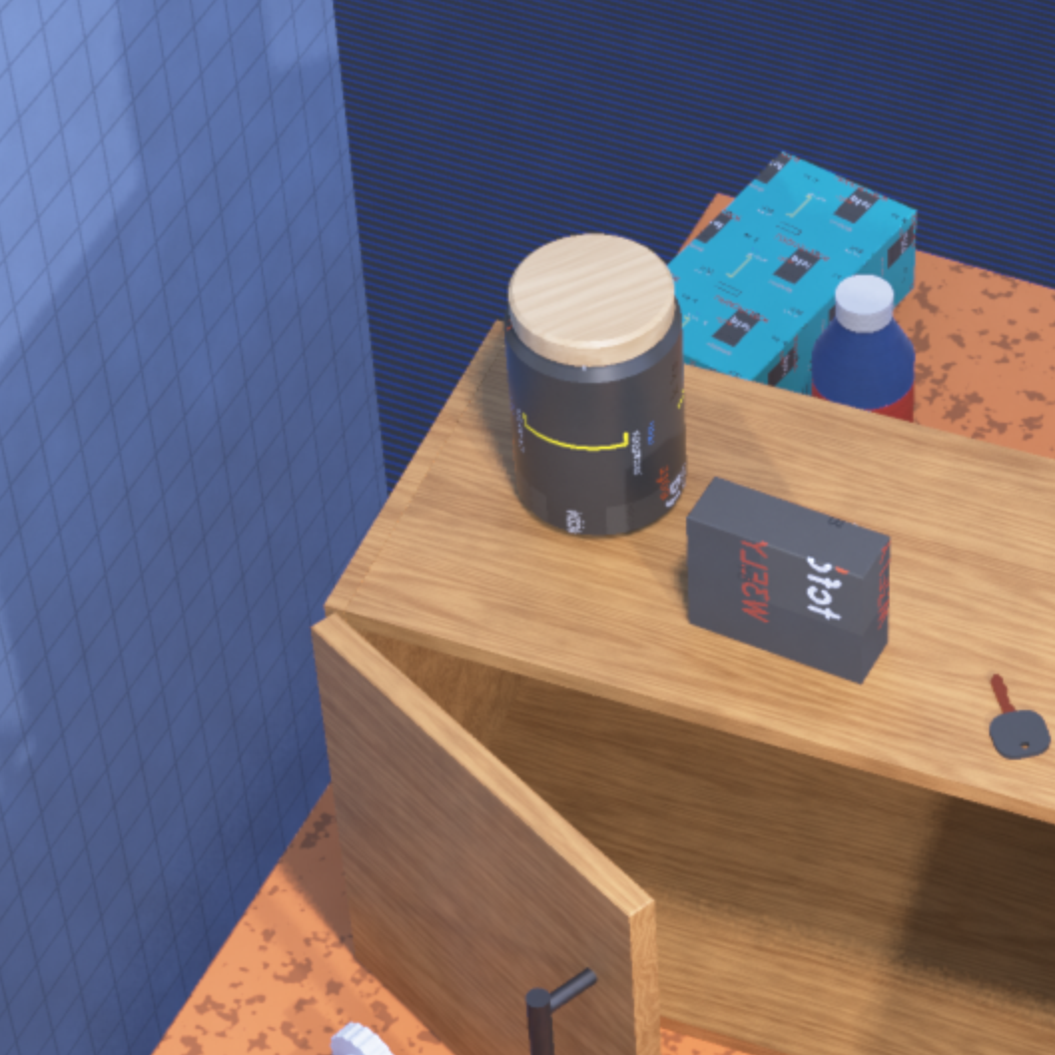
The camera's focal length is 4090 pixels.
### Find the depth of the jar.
About 1.79 m.

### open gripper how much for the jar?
About 0.08 m.

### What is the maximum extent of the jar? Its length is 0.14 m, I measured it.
0.14 m.

